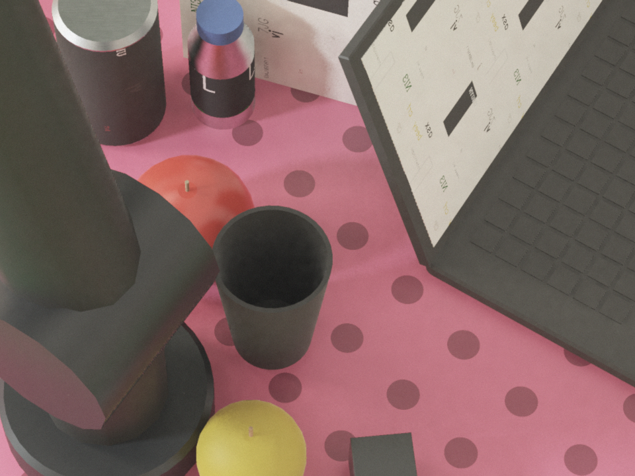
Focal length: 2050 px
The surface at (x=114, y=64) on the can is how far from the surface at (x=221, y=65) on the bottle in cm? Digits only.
7.3
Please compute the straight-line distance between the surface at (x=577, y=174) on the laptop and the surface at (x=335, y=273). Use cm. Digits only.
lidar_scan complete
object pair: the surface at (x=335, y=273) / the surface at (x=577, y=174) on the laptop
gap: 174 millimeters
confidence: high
17.4
